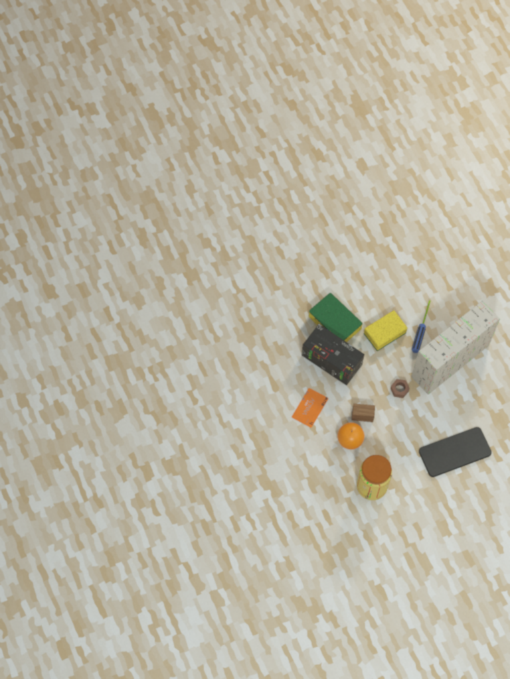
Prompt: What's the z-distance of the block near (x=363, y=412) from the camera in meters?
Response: ~3.23 m

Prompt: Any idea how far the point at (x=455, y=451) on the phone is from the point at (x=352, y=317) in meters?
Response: ~0.4 m

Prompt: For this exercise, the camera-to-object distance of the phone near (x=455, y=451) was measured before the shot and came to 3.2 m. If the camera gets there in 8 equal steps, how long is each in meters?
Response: 0.4 m

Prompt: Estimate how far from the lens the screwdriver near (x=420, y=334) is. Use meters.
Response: ~3.3 m

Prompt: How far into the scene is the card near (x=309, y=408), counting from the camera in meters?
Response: ~3.25 m

